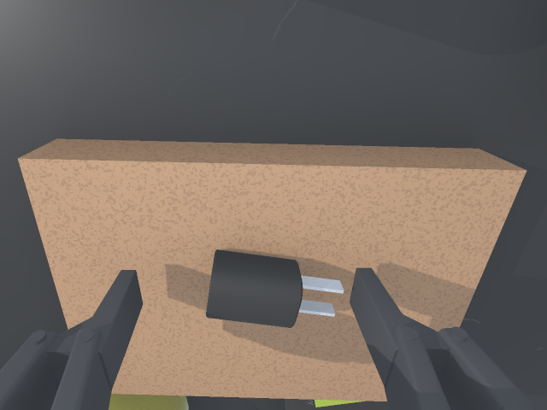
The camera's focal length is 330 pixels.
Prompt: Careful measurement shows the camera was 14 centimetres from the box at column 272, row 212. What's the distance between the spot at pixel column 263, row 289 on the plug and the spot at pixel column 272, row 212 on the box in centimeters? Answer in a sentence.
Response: It comes to 3.3 cm.

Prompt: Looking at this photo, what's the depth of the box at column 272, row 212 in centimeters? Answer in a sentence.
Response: That's given as 14 cm.

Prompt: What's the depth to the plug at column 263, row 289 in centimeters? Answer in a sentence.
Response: The camera is 12.8 cm from the plug at column 263, row 289.

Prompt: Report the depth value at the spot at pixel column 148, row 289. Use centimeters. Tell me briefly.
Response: 15.4 cm.

